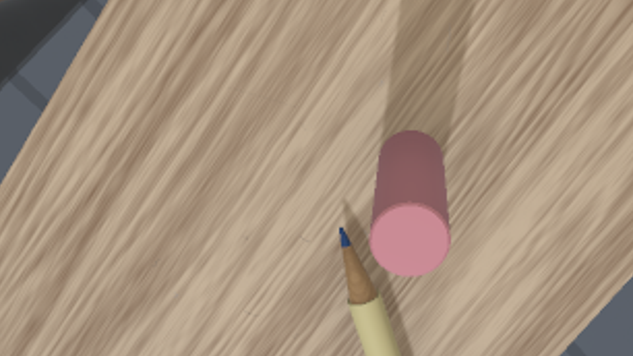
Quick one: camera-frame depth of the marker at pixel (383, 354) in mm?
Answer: 357 mm.
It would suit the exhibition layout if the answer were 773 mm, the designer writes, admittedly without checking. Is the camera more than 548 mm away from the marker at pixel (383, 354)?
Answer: No.
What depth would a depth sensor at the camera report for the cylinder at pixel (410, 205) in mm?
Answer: 268 mm.
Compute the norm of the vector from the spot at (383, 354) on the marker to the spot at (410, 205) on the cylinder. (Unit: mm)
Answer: 110 mm.
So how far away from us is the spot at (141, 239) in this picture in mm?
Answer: 365 mm.
